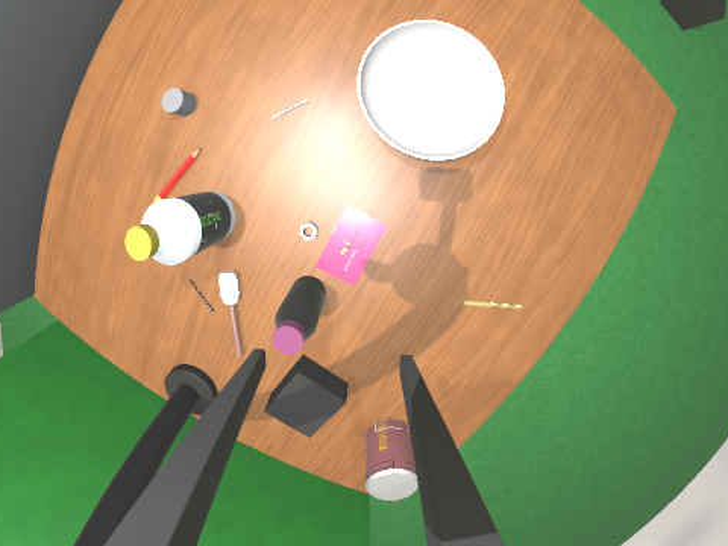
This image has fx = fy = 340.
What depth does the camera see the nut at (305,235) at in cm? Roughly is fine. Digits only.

39

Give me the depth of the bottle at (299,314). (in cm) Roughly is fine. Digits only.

32

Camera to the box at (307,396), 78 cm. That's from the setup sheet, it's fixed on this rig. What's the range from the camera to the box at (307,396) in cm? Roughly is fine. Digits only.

78

